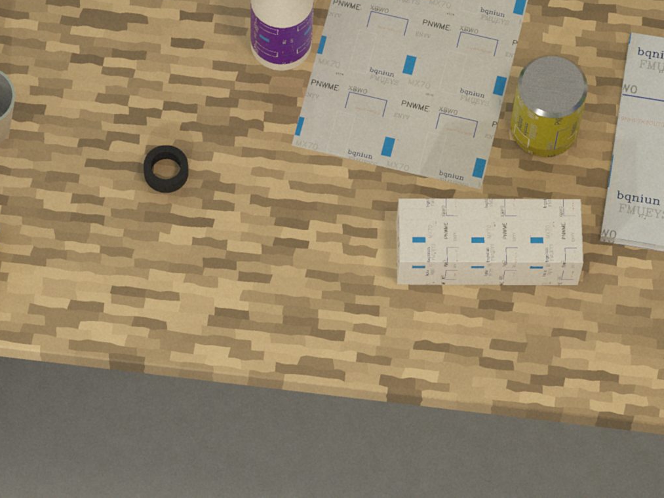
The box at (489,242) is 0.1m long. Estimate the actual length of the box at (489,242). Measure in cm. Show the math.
Real span ≈ 10.0 cm (from the question)
So the length is 10.0 cm.
